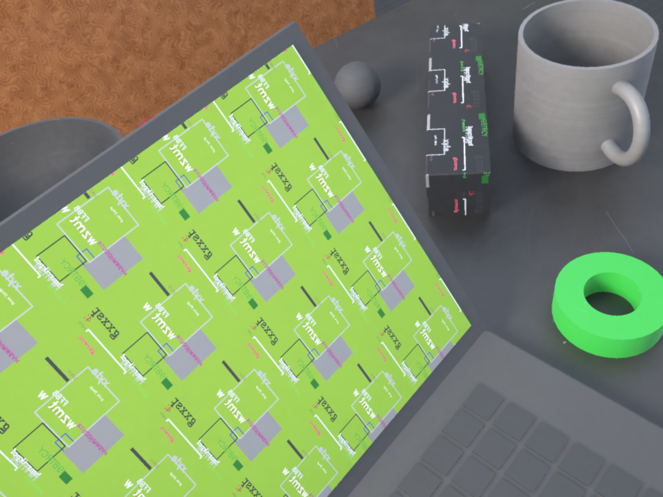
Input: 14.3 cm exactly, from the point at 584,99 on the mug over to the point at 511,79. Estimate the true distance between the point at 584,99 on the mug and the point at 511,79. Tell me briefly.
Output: I get 14.3 cm.
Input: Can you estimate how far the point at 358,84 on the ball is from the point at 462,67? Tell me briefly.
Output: It comes to 8.6 cm.
